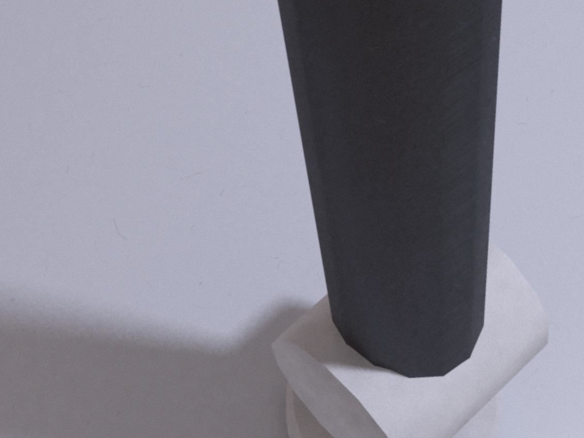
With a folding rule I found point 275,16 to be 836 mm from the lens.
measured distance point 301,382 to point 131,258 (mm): 192
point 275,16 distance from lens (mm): 836
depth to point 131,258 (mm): 757
